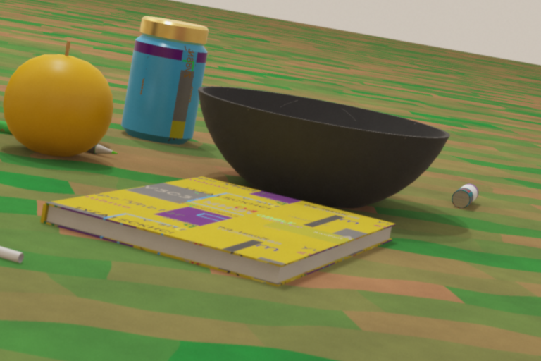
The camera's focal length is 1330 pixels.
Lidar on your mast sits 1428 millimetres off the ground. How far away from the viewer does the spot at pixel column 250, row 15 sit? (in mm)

5205 millimetres

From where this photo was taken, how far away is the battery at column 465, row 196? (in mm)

1011 millimetres

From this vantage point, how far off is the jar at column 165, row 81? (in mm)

1058 millimetres

